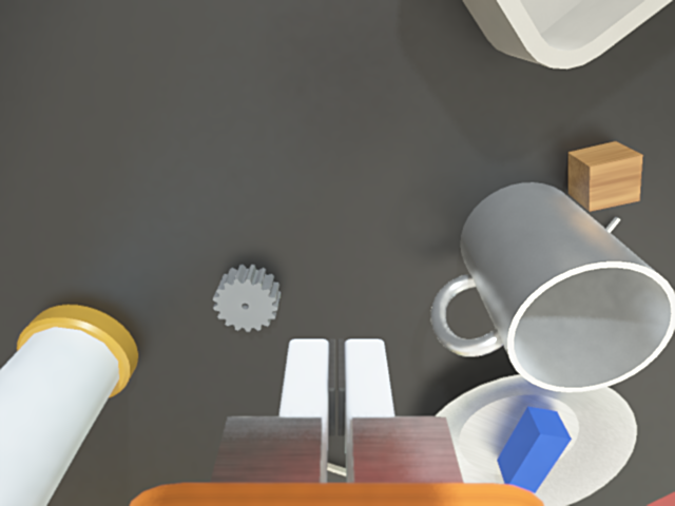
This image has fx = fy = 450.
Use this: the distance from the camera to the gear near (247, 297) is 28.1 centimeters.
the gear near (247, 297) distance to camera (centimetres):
28.1
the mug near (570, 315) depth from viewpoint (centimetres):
25.4
